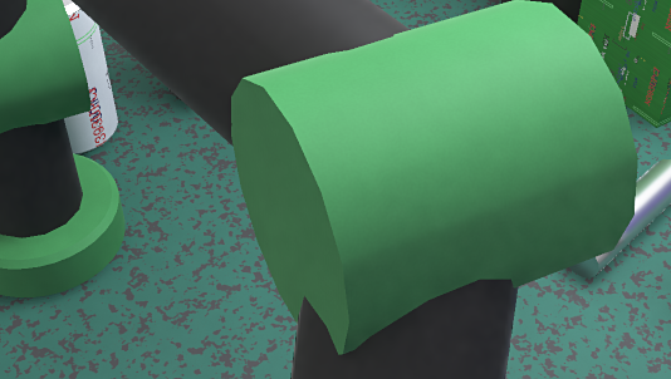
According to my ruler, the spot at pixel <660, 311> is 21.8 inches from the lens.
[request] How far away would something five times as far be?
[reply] 109 inches
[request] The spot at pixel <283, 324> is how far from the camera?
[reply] 21.6 inches
